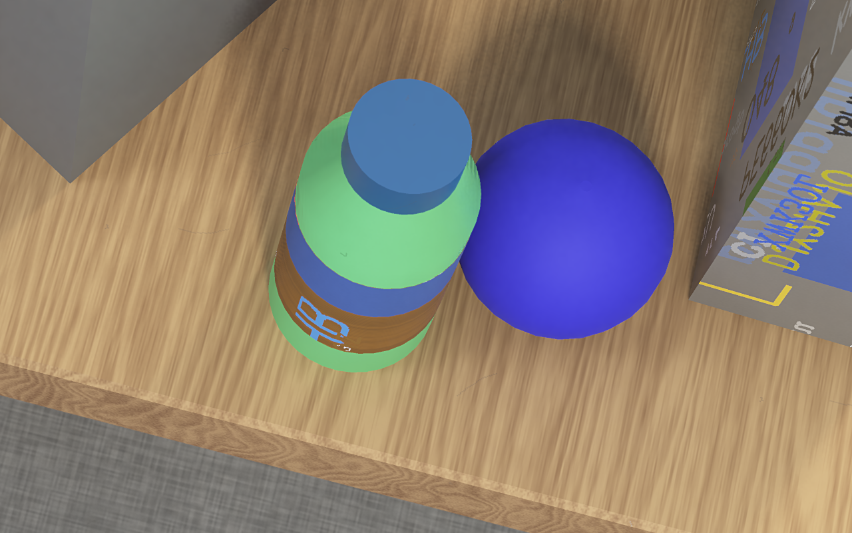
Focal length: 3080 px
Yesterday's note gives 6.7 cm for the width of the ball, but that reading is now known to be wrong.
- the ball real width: 5.2 cm.
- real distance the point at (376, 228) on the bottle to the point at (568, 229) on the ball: 6.3 cm.
